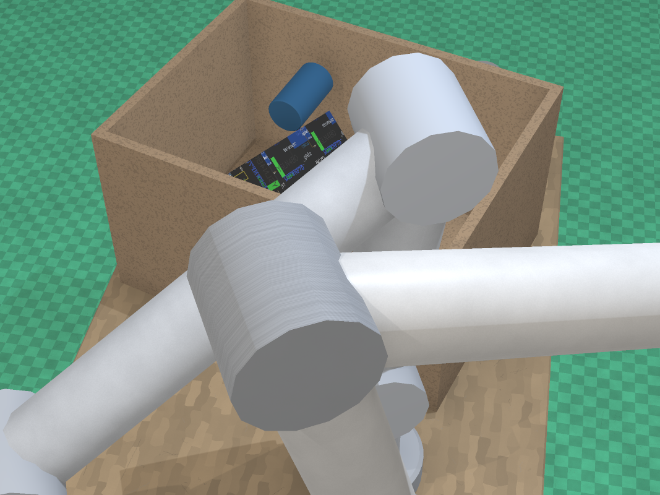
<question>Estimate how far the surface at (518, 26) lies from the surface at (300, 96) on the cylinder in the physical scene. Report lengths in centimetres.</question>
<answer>180.3</answer>
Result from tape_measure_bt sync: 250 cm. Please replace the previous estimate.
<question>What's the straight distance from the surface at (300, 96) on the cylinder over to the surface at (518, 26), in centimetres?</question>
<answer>250</answer>
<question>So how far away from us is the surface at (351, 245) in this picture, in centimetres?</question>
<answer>112.1</answer>
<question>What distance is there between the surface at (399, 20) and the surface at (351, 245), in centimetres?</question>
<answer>309.3</answer>
